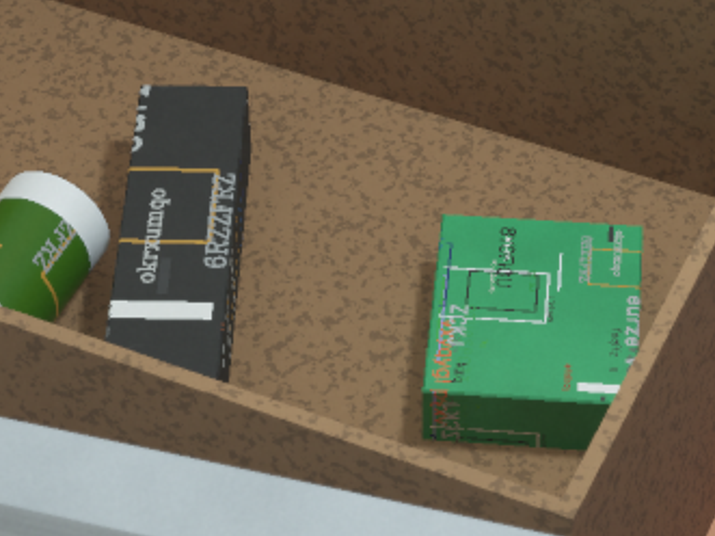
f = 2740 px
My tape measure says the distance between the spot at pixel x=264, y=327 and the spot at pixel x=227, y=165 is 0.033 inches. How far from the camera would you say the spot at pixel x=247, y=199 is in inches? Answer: 41.7 inches.
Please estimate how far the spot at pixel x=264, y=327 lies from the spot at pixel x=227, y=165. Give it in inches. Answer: Roughly 2.5 inches. The 0.033 inches figure must have the wrong number or unit.
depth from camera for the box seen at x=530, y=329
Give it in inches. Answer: 38.3 inches.
